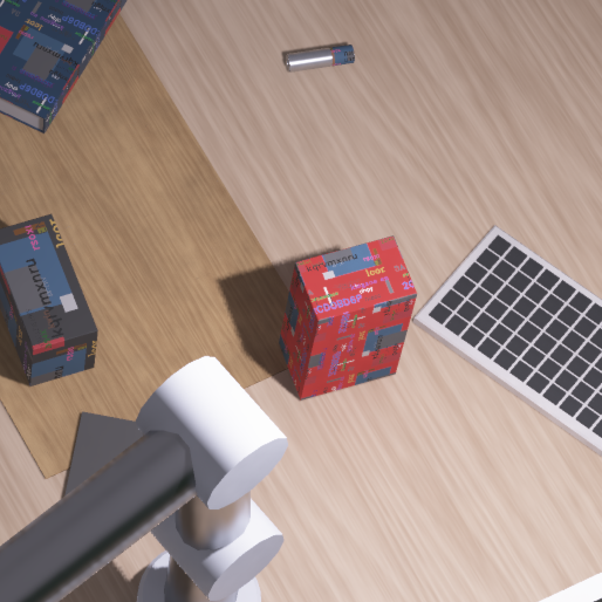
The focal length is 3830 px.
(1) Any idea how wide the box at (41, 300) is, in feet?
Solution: 0.3
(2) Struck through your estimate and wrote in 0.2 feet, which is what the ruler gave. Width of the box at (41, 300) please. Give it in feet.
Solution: 0.2
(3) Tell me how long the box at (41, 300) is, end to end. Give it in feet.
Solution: 0.4
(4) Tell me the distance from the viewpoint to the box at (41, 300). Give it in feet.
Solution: 8.9
